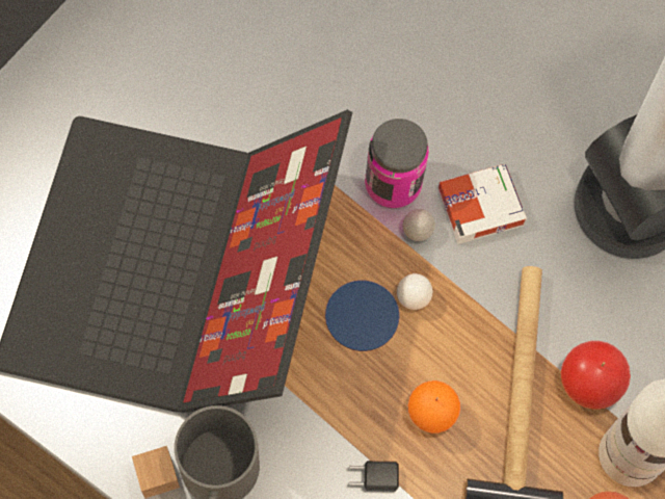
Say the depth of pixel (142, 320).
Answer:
About 1.67 m.
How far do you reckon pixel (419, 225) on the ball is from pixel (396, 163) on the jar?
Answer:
About 0.1 m.
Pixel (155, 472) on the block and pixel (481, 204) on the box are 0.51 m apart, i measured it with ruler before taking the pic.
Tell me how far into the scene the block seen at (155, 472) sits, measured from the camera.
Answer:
About 1.56 m.
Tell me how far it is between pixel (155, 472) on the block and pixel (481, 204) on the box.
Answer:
0.51 m.
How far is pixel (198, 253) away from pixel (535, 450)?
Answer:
About 0.46 m.
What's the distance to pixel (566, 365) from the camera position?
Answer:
About 1.61 m.
